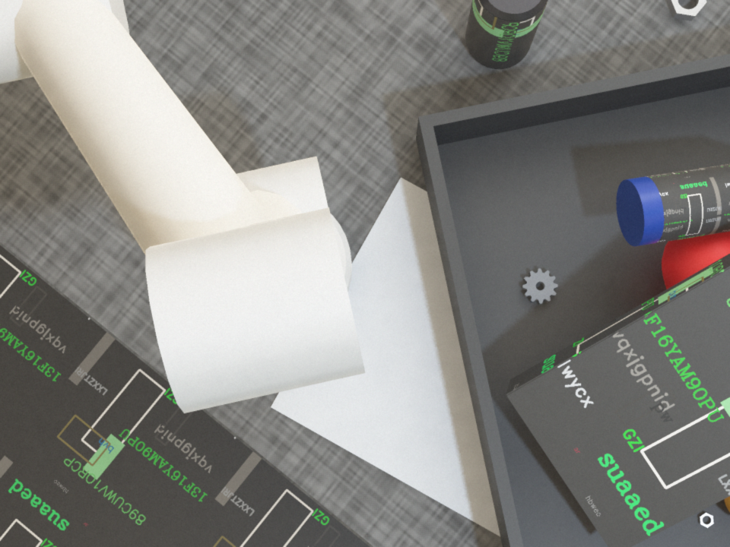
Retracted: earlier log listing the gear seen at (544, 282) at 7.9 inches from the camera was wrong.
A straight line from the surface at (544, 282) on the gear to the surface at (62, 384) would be 38.4 inches long.
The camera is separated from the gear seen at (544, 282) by 42.4 inches.
